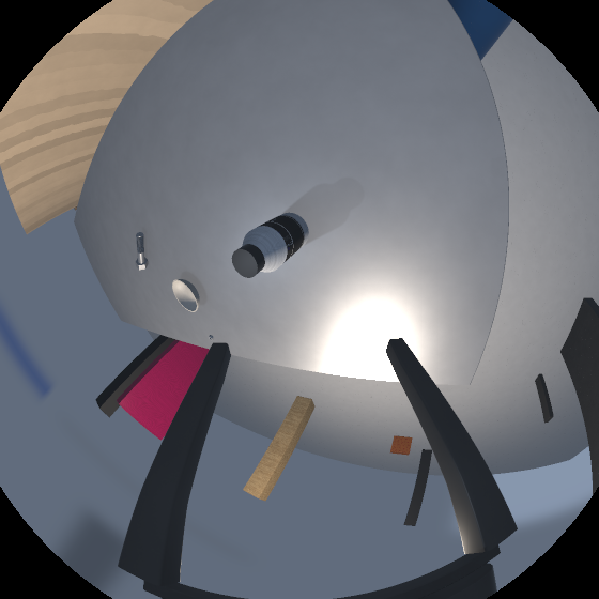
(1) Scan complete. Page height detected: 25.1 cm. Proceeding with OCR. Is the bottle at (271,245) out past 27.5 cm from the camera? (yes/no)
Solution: No.
